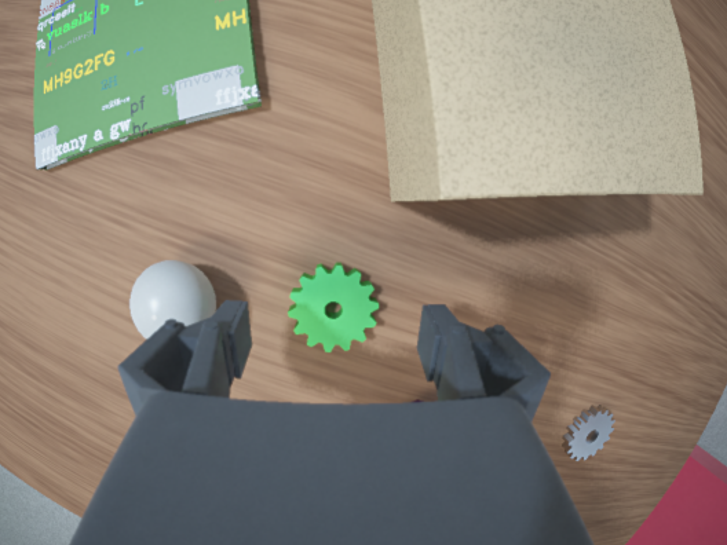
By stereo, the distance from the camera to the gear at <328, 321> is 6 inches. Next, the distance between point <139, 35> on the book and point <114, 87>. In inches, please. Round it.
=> Around 1 inch
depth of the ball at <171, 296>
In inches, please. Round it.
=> Around 5 inches
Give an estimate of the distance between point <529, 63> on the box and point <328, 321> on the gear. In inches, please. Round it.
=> Around 5 inches
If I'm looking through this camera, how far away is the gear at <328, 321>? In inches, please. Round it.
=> 6 inches
